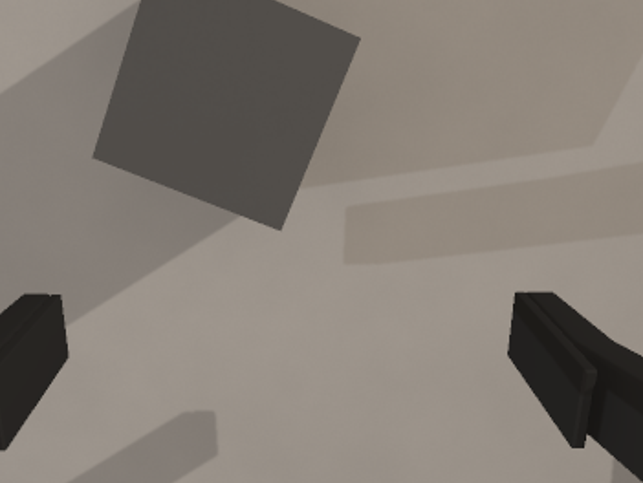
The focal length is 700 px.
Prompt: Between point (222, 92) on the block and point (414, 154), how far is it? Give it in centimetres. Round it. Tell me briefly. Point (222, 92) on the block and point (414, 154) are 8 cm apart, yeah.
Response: From what you told me, 8 cm.

